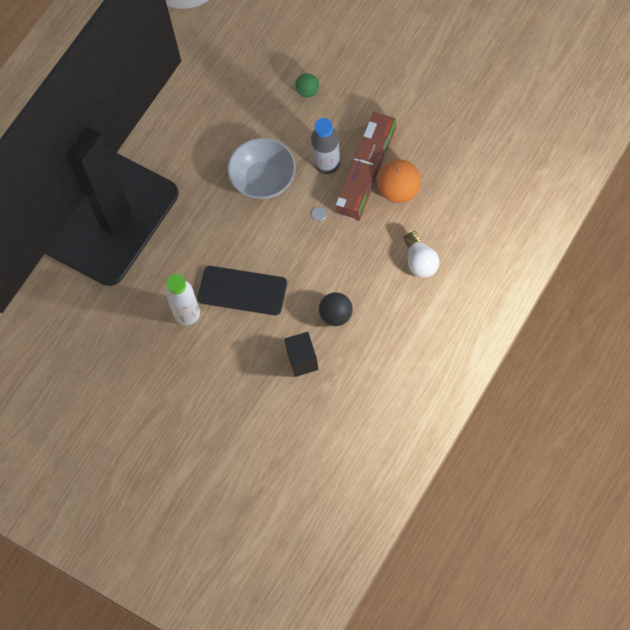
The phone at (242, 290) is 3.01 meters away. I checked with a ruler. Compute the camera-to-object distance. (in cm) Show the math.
Distance = 301.0 cm (as stated)
There's nothing to calculate: the depth is 301.0 cm.
